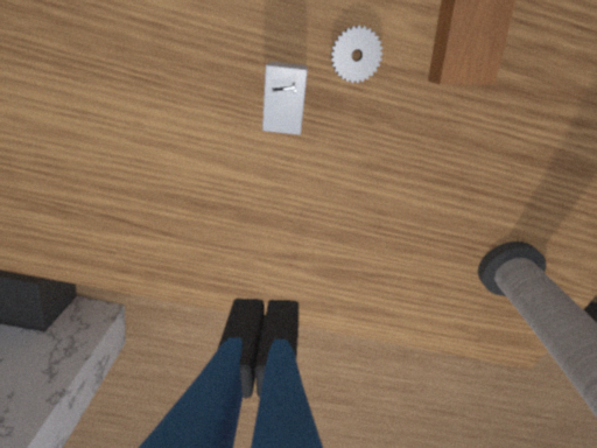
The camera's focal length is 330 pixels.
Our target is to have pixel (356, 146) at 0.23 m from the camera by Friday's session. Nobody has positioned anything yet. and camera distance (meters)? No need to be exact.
0.42 m

